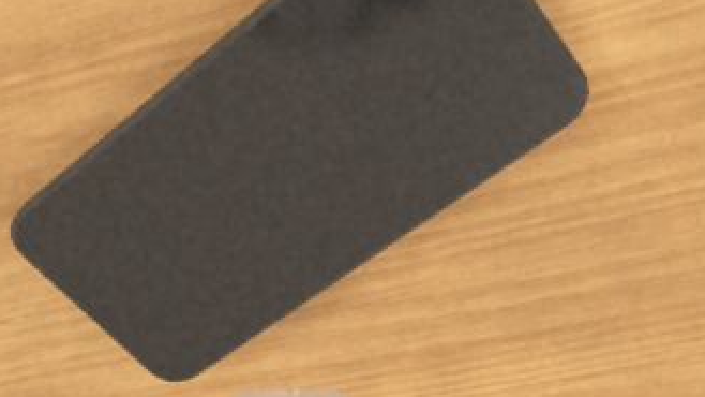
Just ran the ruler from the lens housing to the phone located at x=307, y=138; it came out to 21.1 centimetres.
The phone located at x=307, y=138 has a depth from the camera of 21.1 centimetres.
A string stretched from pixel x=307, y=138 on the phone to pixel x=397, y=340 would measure 7.5 centimetres.
